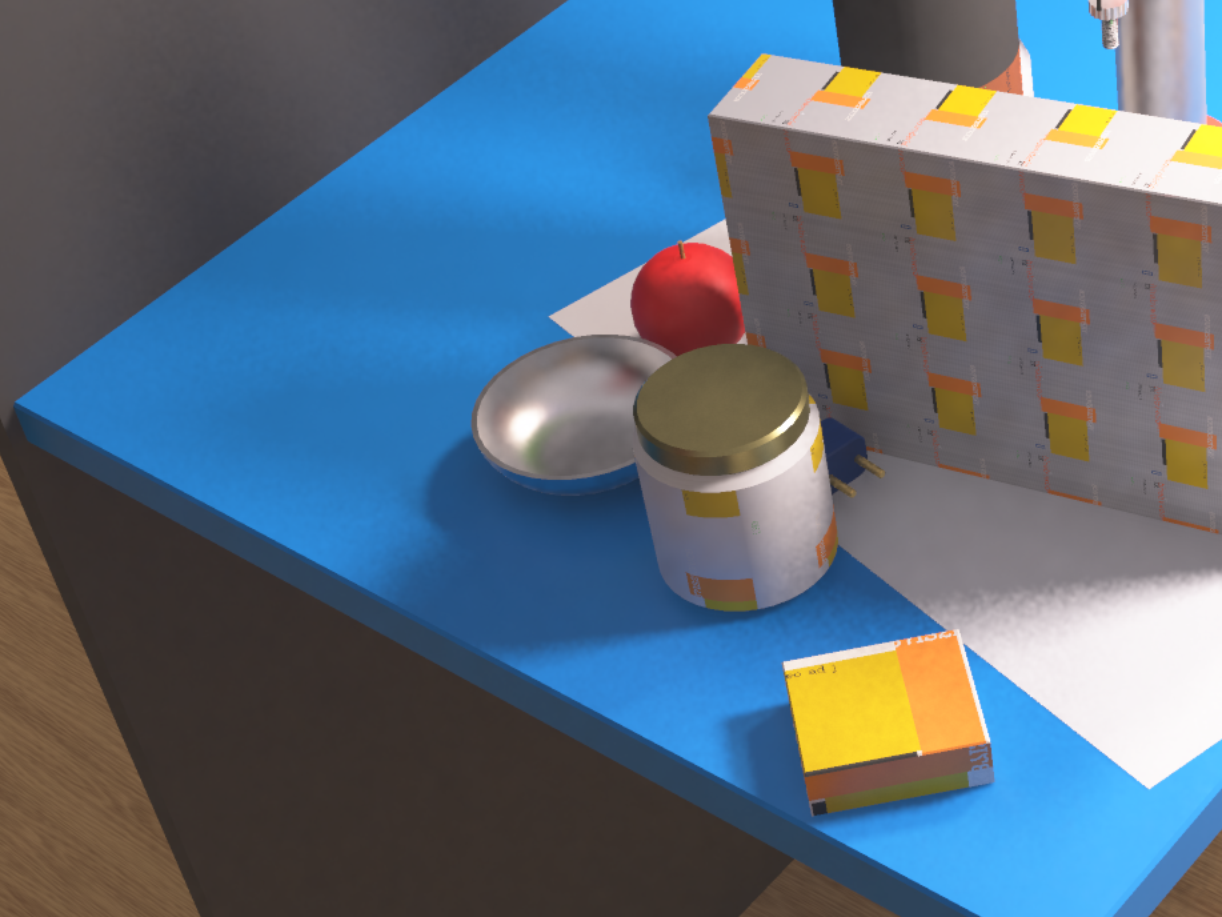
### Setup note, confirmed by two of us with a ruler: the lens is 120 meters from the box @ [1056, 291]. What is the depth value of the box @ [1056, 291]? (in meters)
It looks closer to 1.153 meters, so I'd double-check that 120 meters.

